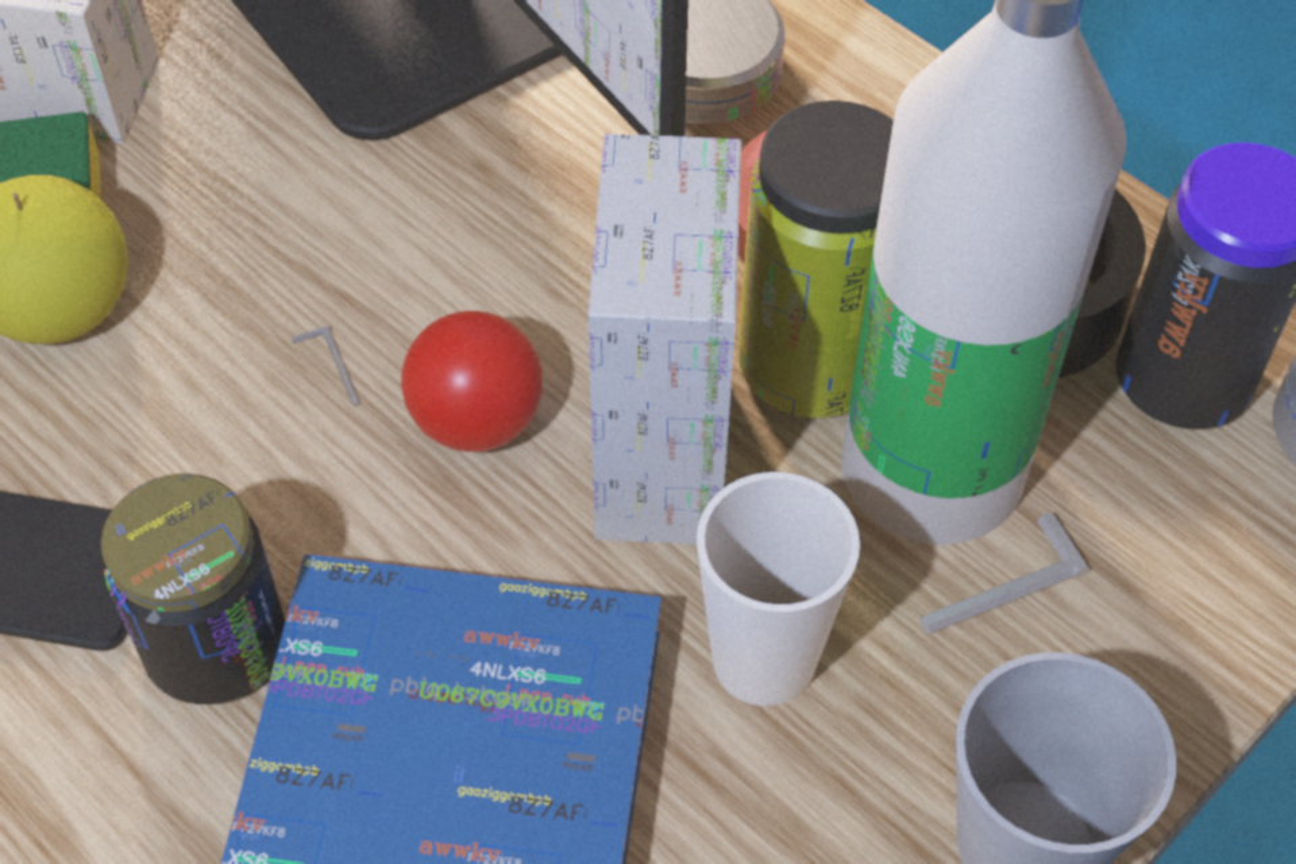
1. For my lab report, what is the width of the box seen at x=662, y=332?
5.8 centimeters
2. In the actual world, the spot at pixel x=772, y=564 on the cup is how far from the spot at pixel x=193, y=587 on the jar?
24.7 centimeters
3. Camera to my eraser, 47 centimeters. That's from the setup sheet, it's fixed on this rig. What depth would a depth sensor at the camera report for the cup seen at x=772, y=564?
86.3 centimeters
